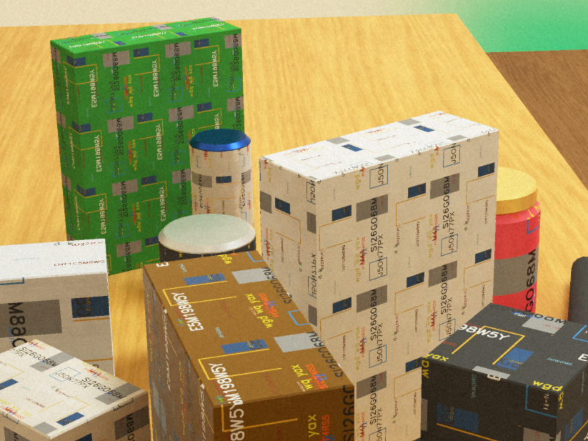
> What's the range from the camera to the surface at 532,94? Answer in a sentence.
I'd say 484.2 centimeters.
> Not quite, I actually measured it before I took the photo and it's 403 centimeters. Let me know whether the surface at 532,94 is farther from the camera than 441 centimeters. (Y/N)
N.
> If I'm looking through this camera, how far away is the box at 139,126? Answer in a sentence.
The camera is 101 centimeters from the box at 139,126.
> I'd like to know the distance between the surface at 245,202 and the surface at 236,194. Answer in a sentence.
It comes to 1.1 centimeters.
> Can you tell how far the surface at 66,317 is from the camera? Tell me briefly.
68.9 centimeters.
